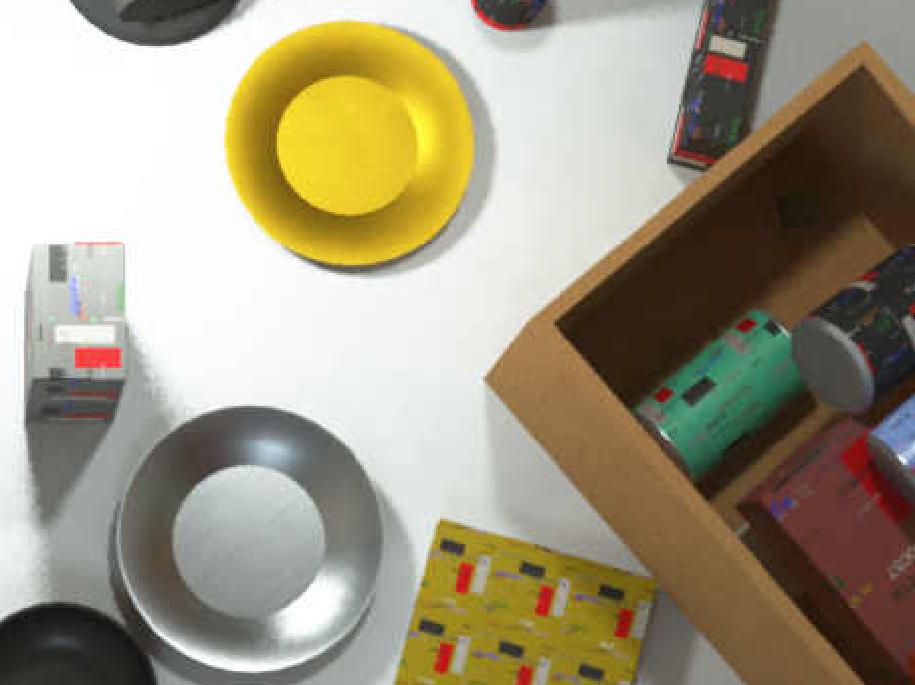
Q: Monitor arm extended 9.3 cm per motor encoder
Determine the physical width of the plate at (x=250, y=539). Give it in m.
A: 0.18 metres
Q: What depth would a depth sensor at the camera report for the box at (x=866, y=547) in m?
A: 2.87 metres
